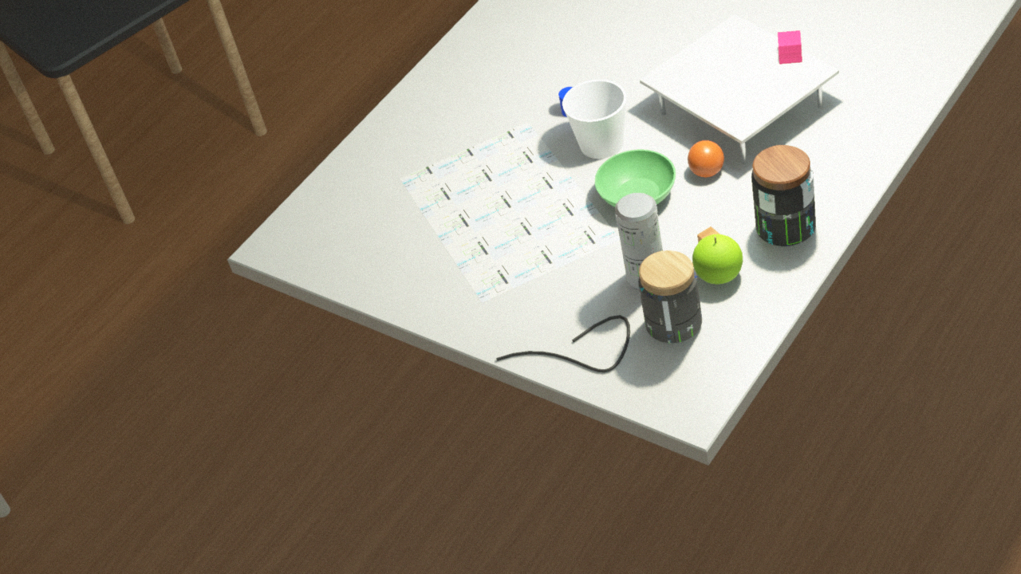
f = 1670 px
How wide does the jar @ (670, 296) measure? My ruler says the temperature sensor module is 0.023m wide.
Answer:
0.07m
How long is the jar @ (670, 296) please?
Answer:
It measures roughly 0.12m.
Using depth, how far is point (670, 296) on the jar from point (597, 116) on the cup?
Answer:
The distance is about 0.44m.
